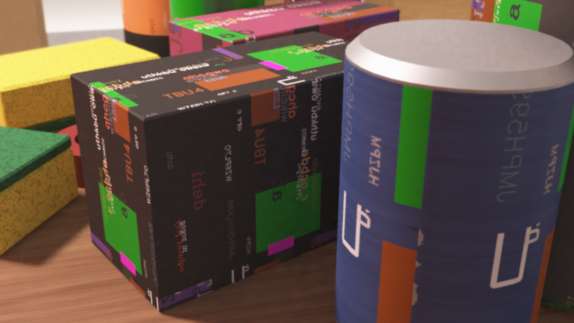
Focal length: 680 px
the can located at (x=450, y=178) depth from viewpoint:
0.19 m
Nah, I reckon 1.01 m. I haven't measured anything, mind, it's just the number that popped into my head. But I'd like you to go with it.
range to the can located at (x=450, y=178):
0.19 m
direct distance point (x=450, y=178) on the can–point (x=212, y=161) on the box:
0.1 m
